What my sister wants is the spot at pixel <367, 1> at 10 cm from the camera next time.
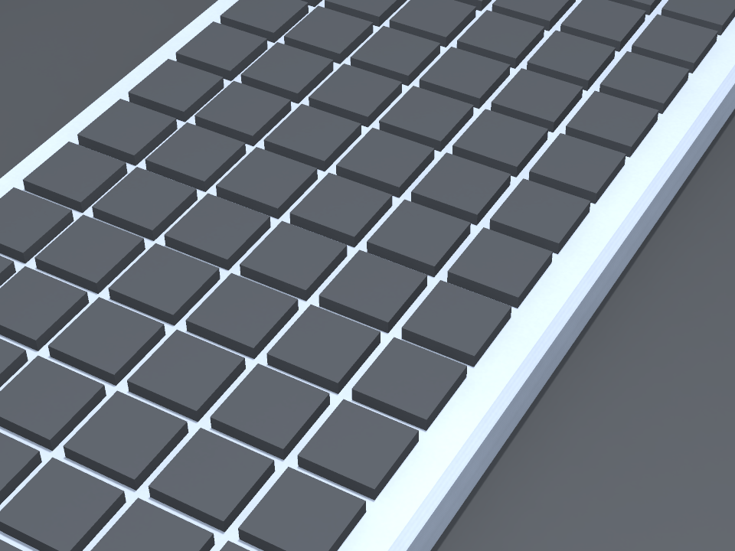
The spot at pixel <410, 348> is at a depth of 29 cm.
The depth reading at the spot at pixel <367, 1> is 39 cm.
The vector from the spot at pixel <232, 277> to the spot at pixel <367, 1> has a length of 11 cm.
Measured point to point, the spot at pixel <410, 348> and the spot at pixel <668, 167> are 8 cm apart.
